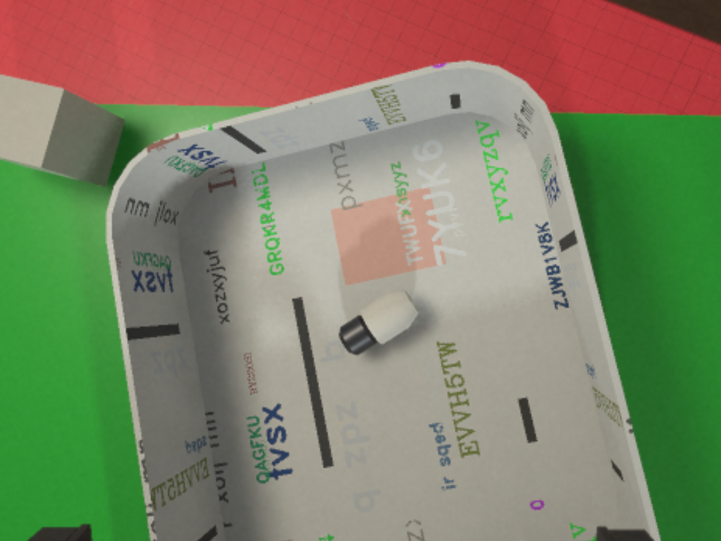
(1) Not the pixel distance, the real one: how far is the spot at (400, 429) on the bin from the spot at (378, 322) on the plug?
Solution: 5 centimetres
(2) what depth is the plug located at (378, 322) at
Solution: 25 centimetres
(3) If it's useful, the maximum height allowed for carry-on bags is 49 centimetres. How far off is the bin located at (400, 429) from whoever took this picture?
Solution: 27 centimetres
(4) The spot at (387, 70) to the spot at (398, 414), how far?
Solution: 16 centimetres
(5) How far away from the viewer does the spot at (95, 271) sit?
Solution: 30 centimetres
